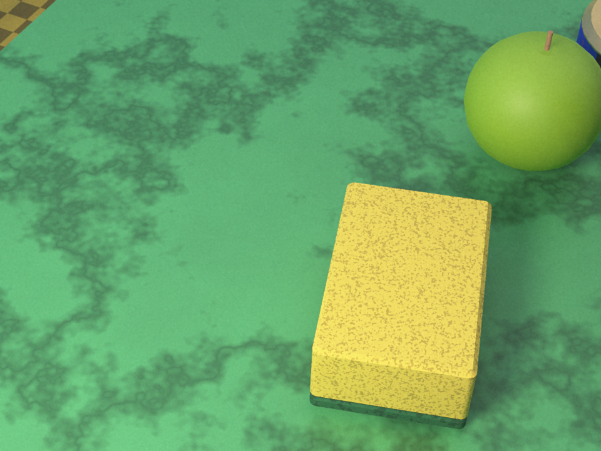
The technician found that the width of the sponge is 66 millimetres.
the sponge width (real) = 66 millimetres
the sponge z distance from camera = 497 millimetres
